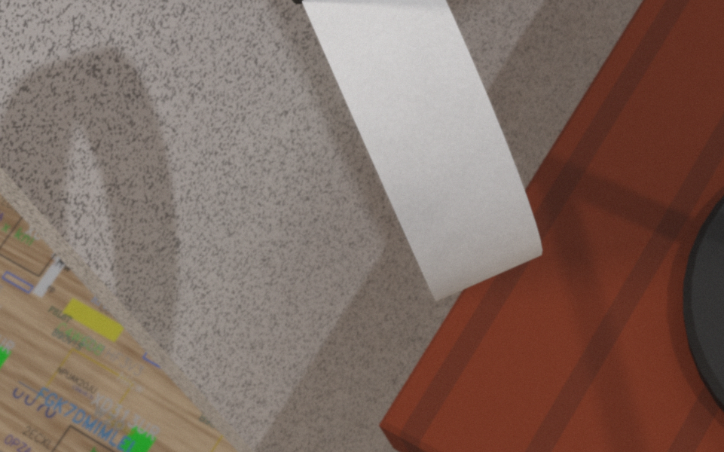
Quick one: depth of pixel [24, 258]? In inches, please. Roughly 67 inches
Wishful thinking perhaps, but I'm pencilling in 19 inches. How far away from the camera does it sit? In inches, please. Roughly 67 inches
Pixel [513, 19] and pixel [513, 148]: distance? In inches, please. Roughly 4 inches
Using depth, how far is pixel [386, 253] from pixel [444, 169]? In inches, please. Roughly 18 inches
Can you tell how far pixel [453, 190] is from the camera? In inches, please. Roughly 12 inches
